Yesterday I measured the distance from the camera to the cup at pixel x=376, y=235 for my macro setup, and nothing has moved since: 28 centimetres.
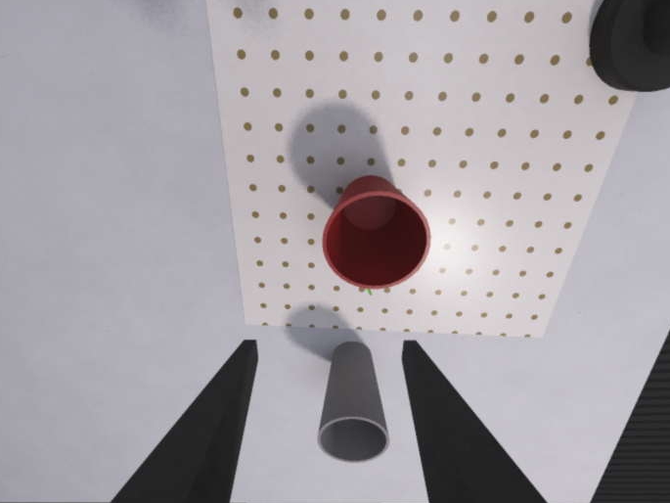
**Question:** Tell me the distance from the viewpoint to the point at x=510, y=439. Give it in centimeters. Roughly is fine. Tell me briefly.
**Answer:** 41 centimetres from the camera.

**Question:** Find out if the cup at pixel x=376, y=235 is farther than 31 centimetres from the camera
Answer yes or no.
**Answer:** no

